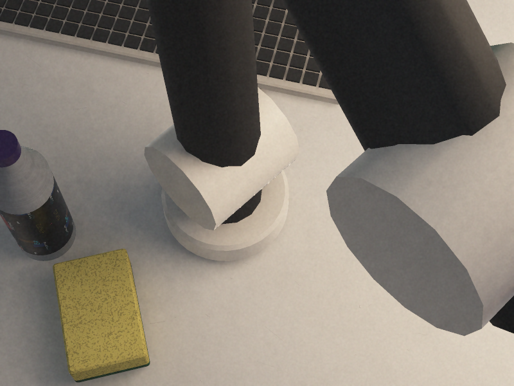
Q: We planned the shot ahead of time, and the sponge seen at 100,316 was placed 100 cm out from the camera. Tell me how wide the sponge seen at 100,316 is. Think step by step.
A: Distance from the camera ≈ 100.0 cm, as given
Edge pixels: (61, 323), (139, 308)
Apparent size = √((139 − 61)² + (323 − 308)²) = 79 px
Focal length ≈ 900 px
Physical size = distance from the camera × apparent size / focal length = 100.0 × 79 / 900 = 8.8 cm
